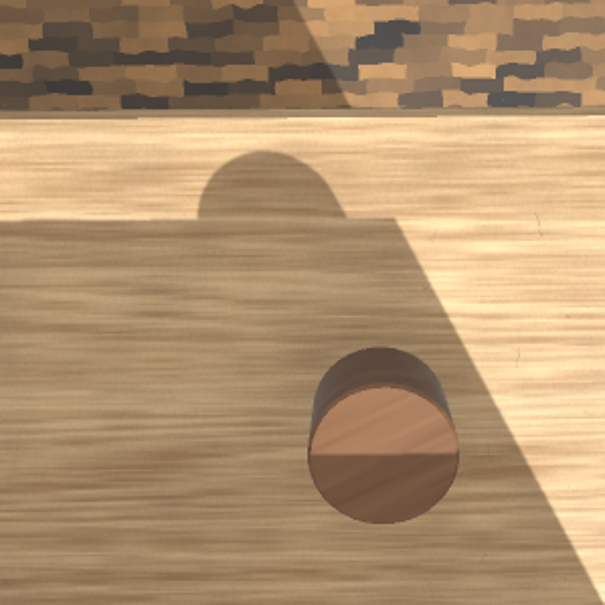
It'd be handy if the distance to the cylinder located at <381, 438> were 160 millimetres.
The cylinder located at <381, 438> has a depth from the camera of 201 millimetres.
